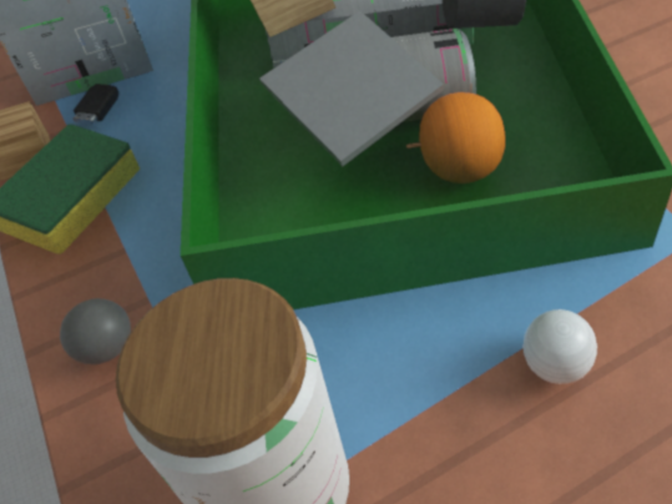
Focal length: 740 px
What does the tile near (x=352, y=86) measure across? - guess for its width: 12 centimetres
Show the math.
Depth ≈ 52.4 cm
Endpoints: (300, 122), (401, 47)
Span in the image = √((401 - 300)² + (122 - 47)²) = 126 px
Real span = depth · span in the image / focal length = 52.4 · 126 / 740 = 8.9 cm
